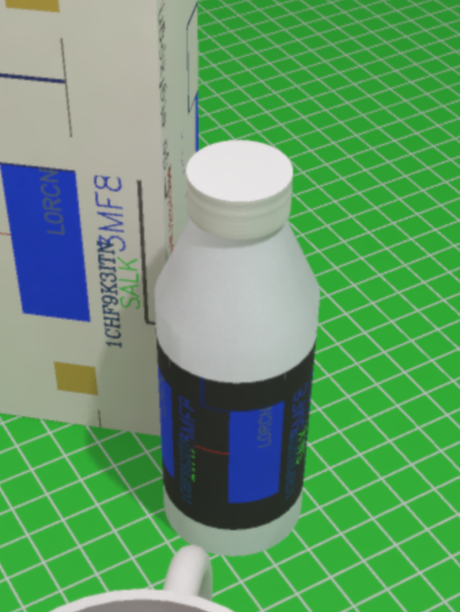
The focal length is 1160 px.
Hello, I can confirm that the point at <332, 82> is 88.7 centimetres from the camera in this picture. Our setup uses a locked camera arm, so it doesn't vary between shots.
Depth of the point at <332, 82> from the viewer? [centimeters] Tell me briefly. From what you told me, 88.7 centimetres.
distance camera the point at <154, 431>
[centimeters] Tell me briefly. It's 61 centimetres away.
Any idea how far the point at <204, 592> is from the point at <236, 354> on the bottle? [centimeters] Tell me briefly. 9.7 centimetres
